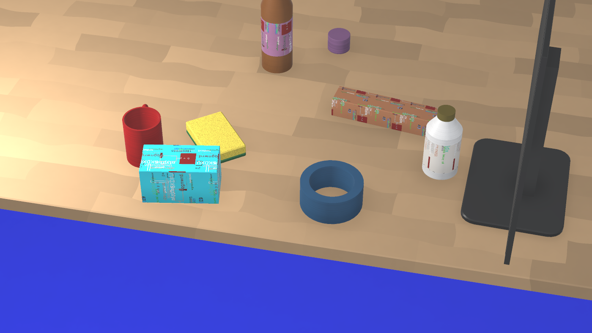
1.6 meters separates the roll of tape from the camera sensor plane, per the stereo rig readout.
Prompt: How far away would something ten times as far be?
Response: Going by the figure you gave, it's 16 meters.

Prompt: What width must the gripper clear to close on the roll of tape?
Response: 0.09 meters wide.

